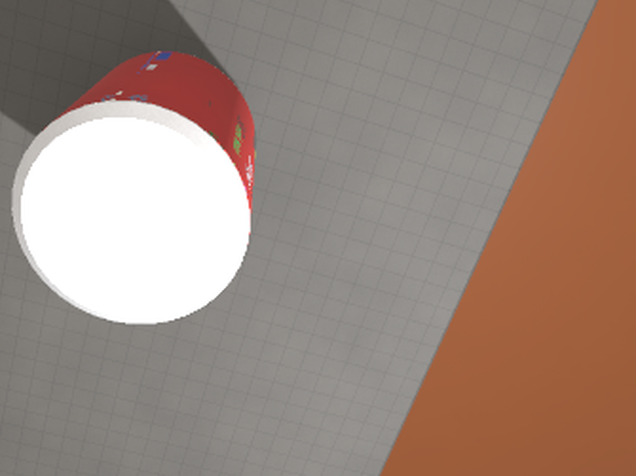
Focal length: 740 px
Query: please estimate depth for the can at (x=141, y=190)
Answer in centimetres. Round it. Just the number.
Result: 22
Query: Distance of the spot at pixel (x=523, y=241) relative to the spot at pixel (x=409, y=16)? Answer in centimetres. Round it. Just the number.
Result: 86
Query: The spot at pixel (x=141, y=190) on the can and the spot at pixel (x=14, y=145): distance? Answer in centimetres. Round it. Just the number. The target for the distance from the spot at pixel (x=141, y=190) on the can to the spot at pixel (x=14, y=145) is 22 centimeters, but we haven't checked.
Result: 13
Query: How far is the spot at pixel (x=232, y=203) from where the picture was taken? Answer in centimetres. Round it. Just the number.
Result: 23
